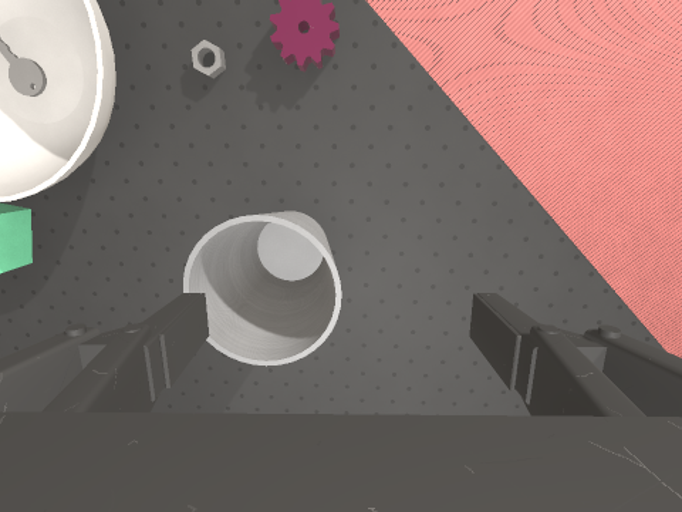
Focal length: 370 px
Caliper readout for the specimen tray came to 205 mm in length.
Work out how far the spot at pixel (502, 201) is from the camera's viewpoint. 279 mm.
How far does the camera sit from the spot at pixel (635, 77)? Maybe 873 mm.
